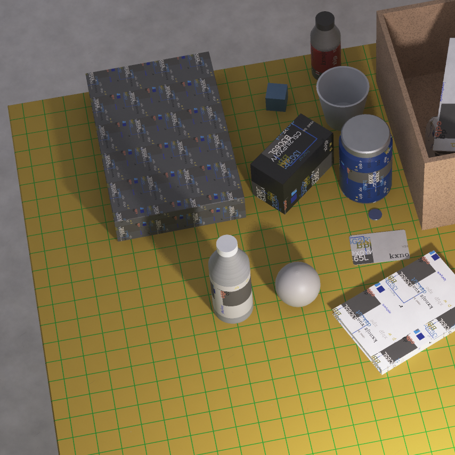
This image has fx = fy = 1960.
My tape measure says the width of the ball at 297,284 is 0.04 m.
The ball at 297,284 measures 0.04 m across.
